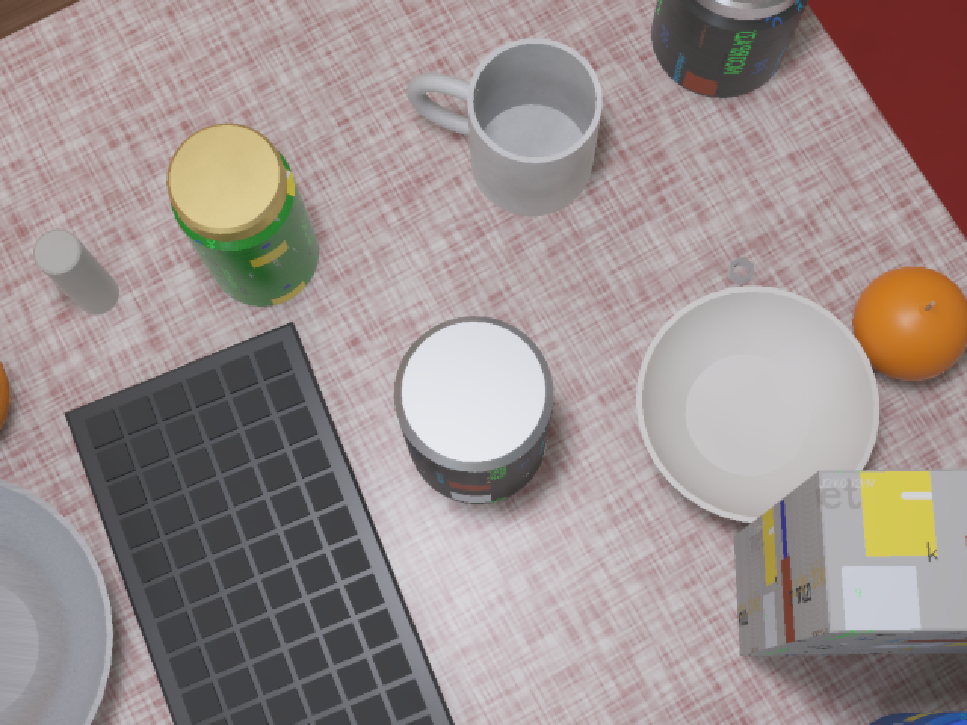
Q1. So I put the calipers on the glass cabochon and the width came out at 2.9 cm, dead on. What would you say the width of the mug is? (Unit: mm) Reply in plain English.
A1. Something like 79mm.

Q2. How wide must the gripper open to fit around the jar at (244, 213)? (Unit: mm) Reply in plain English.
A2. Probably around 57mm.

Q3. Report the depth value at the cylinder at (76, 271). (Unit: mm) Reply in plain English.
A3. Estimated at 708mm.

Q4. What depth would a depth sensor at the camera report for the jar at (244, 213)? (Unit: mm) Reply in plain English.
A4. Approximately 659mm.

